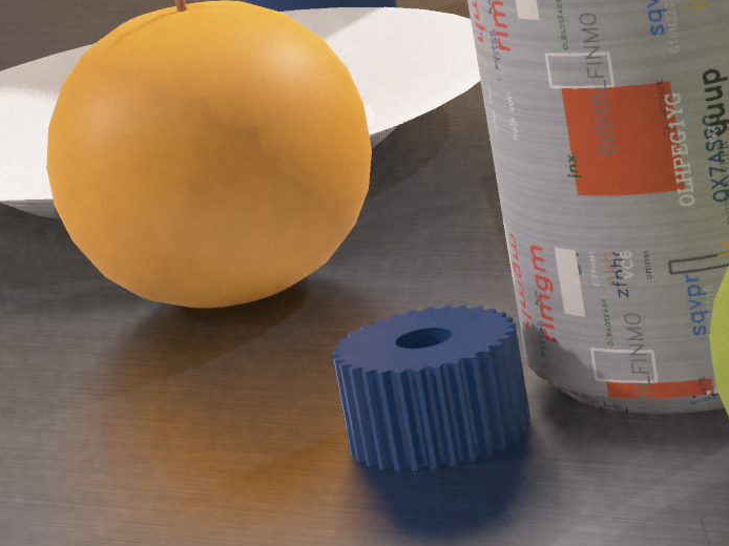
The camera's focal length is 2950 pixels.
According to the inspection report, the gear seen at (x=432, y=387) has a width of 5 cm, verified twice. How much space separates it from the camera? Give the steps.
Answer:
True span = 5.0 cm (as stated)
Edges: (341, 403), (522, 371)
Span in pixels = sqrt((522 - 341)^2 + (403 - 371)^2) = 184 px
Depth = focal length * true span / span in pixels = 2950 * 5.0 / 184 = 80.2 cm
